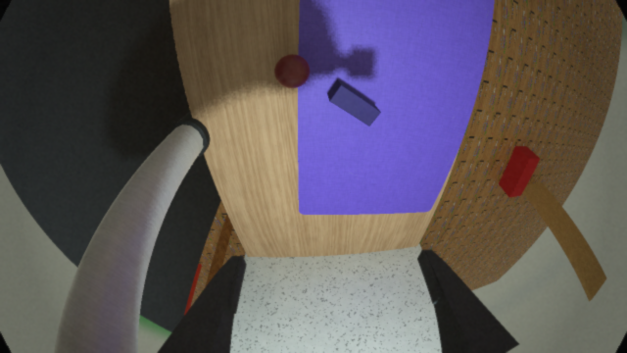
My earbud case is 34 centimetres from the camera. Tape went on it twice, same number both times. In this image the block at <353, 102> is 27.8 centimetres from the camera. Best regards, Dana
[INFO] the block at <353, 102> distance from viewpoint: 27.8 centimetres
